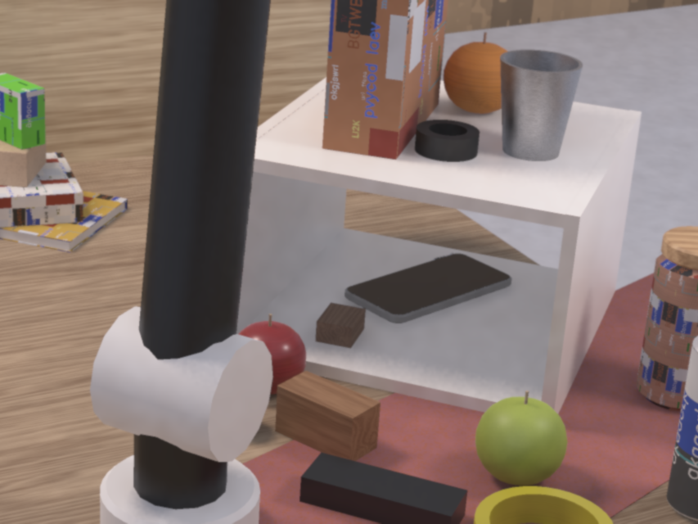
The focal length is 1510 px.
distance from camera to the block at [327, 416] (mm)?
1129
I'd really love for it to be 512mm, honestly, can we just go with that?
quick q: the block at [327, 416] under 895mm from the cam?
No
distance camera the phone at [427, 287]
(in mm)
1389
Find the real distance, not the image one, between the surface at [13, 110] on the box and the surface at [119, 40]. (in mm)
222
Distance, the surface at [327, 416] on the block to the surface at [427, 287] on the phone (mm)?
289
